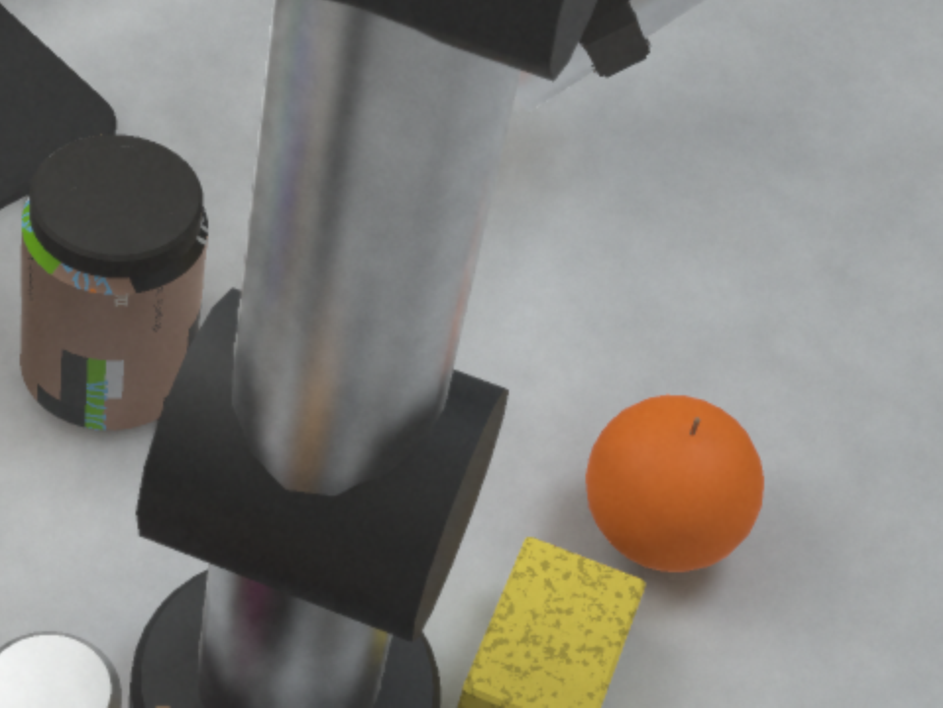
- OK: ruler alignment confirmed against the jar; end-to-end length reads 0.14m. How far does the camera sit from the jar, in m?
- 0.999m
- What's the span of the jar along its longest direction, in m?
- 0.14m
